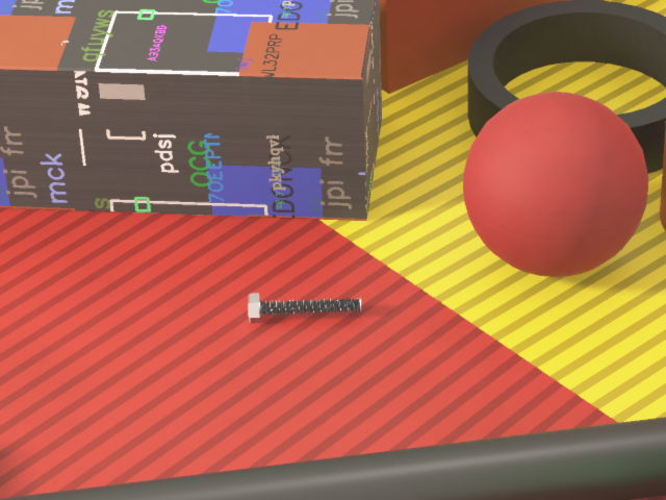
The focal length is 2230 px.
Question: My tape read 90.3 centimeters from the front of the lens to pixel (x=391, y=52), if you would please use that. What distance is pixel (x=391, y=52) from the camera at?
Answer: 90.3 centimeters

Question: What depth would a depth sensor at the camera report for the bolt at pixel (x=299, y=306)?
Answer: approx. 79.8 centimeters

